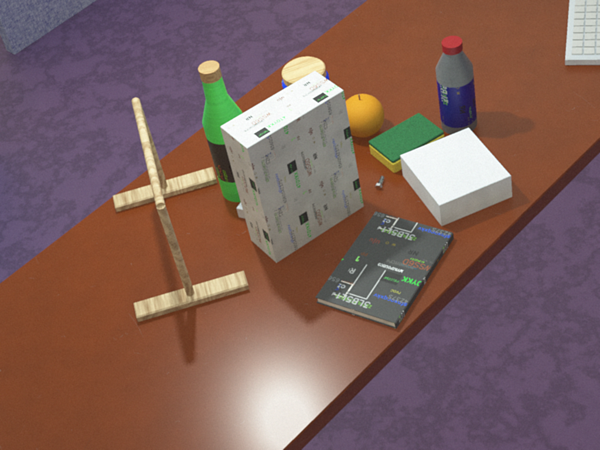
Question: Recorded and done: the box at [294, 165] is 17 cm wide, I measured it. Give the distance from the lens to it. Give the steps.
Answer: Actual size: about 17.0 cm (your figure)
Endpoints: (235, 183), (353, 150)
Apparent size = sqrt((353 - 235)^2 + (183 - 150)^2) = 123 px
Focal length: about 1170 px
Depth = focal length * actual size / apparent size = 1170 * 17.0 / 123 = 161.7 cm
